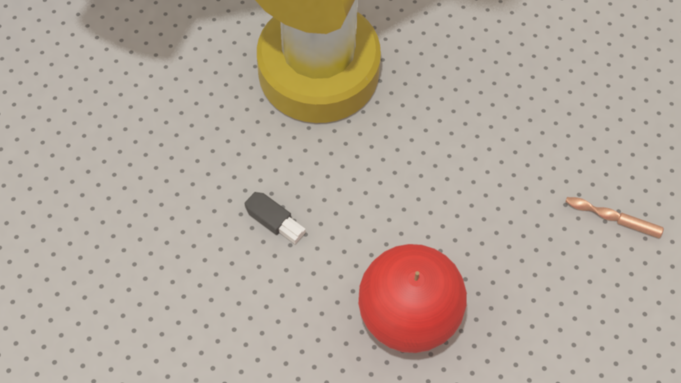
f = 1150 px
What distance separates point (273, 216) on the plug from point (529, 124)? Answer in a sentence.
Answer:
It's about 209 mm.
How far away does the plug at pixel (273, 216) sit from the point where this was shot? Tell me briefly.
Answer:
Estimated at 819 mm.
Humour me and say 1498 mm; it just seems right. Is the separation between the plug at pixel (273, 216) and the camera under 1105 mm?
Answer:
yes
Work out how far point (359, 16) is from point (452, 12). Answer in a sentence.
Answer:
That's roughly 88 mm.
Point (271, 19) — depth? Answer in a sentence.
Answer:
The camera is 870 mm from point (271, 19).
